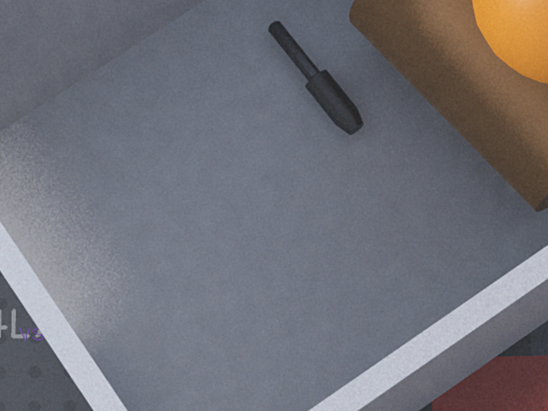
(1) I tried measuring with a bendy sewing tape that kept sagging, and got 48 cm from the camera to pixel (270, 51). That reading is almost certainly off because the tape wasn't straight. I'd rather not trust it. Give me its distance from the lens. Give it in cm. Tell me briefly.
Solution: Pixel (270, 51) sits 66 cm from the camera.
